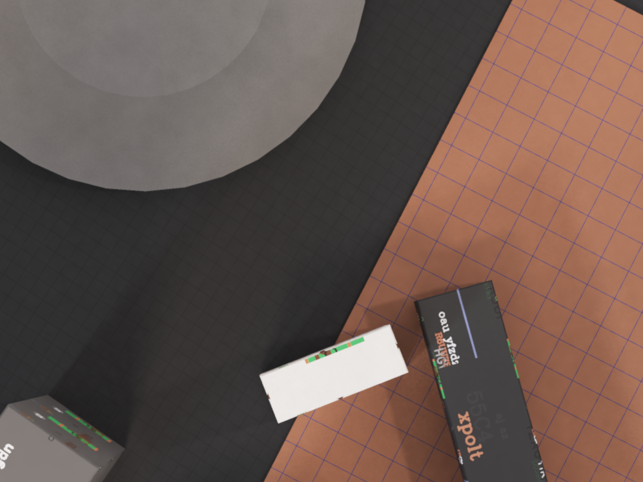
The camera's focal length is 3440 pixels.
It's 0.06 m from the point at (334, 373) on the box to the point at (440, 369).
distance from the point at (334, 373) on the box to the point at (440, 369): 0.06 m.
